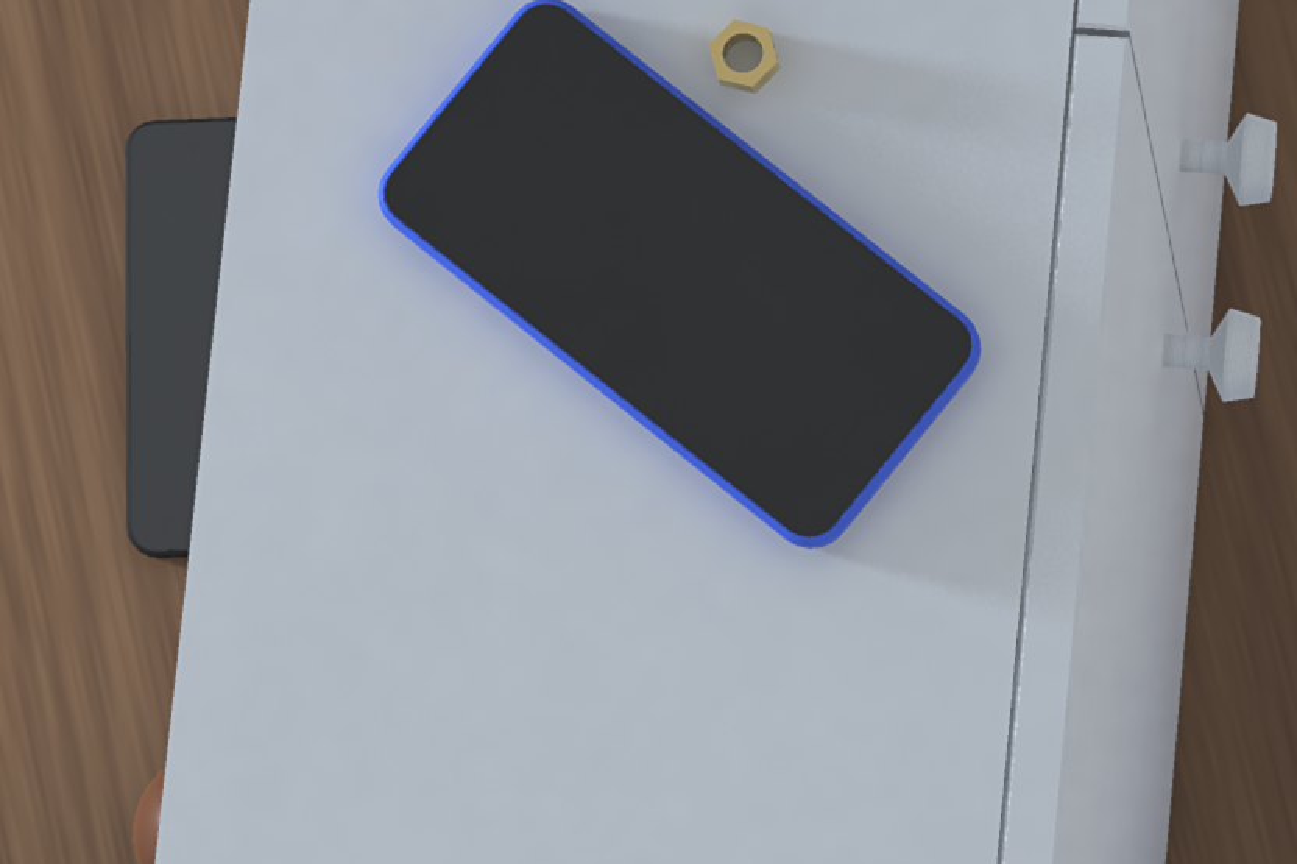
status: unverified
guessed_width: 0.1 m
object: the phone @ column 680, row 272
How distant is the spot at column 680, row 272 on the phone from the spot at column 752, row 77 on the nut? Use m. approximately 0.05 m
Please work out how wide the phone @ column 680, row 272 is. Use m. approximately 0.07 m
